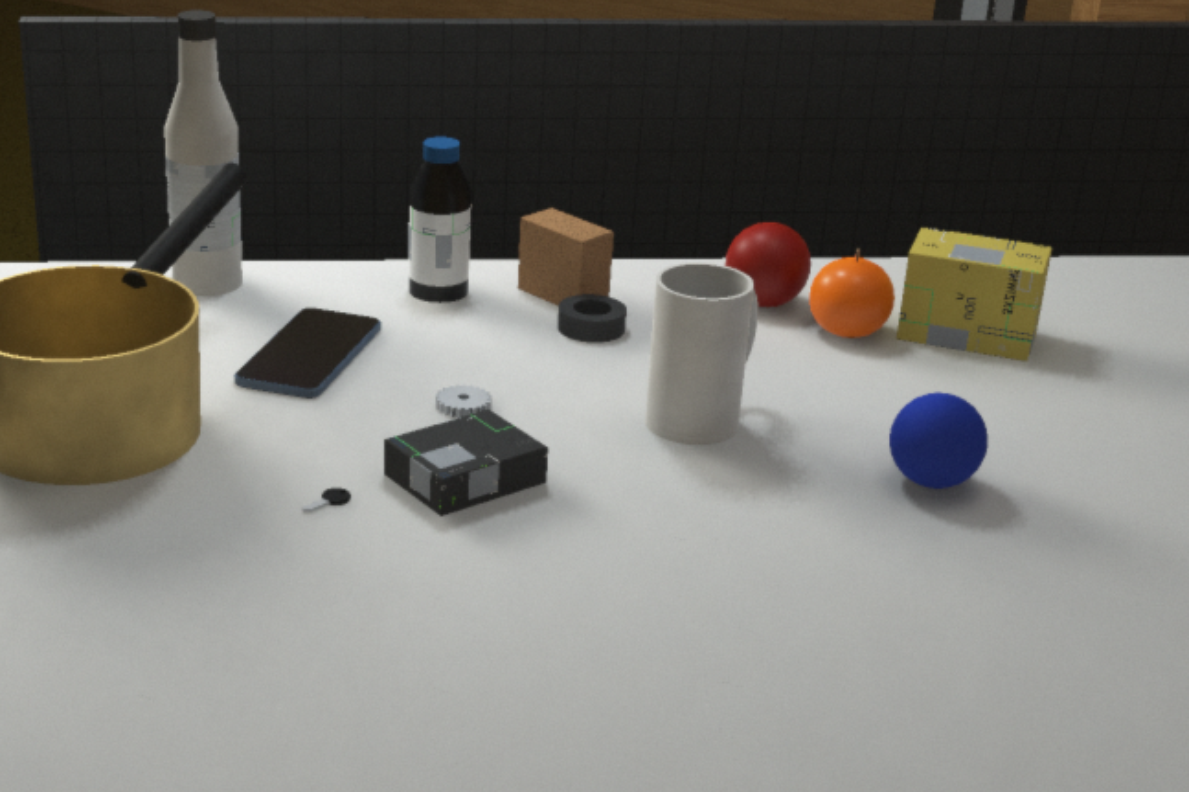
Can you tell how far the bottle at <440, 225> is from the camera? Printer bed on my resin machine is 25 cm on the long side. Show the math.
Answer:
Actual span ≈ 4.9 cm
Opposite edges: (410, 220), (469, 220)
Span in the image = 469 - 410 = 59 px
Focal length ≈ 1880 px
Distance = focal length × actual span / span in the image = 1880 × 4.9 / 59 = 156.1 cm
